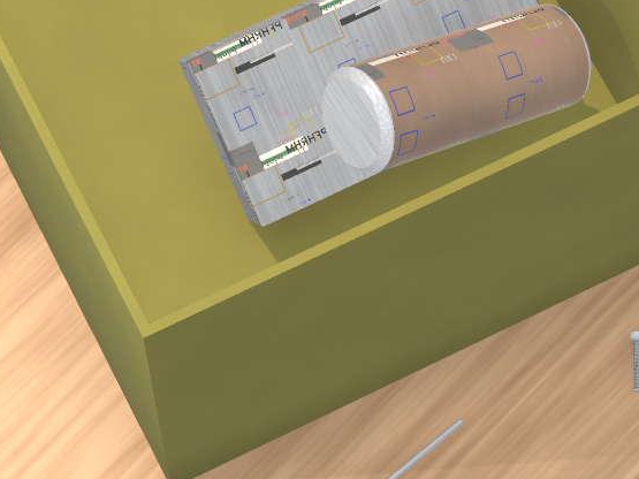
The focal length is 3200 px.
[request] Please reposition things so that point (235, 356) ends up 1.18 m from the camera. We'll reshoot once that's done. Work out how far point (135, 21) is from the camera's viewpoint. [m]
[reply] ~1.68 m
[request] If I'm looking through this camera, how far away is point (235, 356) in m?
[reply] ~1.46 m
